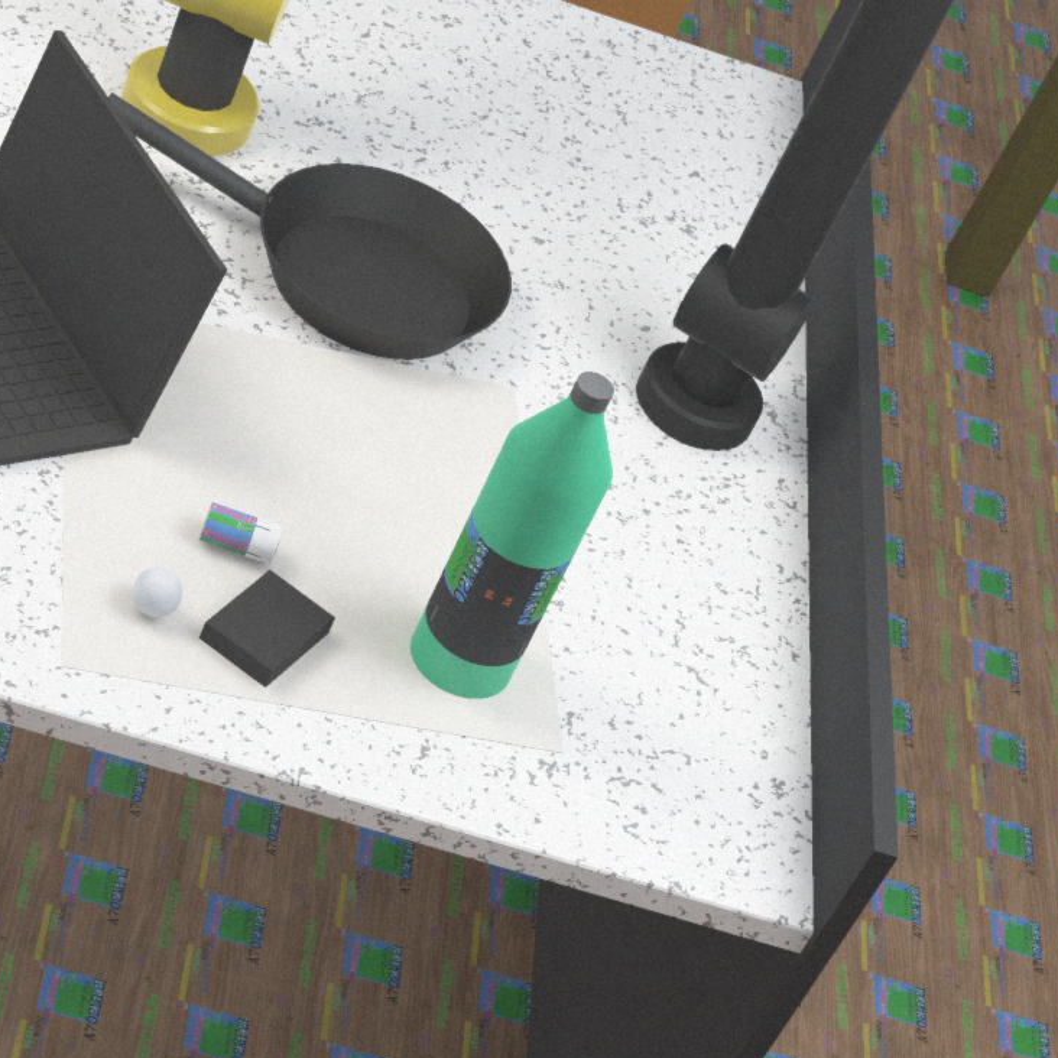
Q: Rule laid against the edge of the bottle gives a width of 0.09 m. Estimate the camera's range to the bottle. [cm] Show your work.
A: Actual span ≈ 9.0 cm, as given
Edges: (472, 507), (572, 557)
Span in pixels = √((572 - 472)² + (557 - 507)²) = 112 px
Focal length ≈ 3190 px
Distance = focal length × actual span / span in pixels = 3190 × 9.0 / 112 = 256.3 cm
